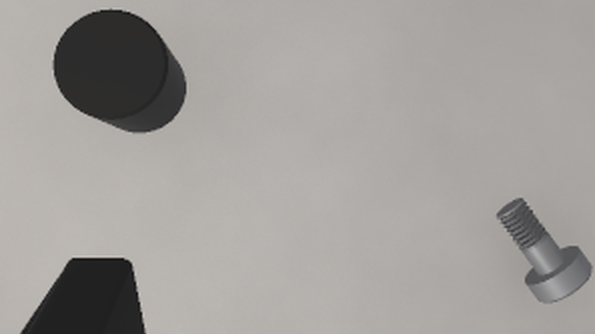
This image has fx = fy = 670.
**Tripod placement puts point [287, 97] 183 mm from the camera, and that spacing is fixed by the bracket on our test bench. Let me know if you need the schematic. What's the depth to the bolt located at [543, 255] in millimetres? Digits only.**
172

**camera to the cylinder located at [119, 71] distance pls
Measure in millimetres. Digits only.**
147

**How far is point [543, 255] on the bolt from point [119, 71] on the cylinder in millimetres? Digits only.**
114

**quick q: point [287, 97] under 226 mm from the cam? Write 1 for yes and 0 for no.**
1

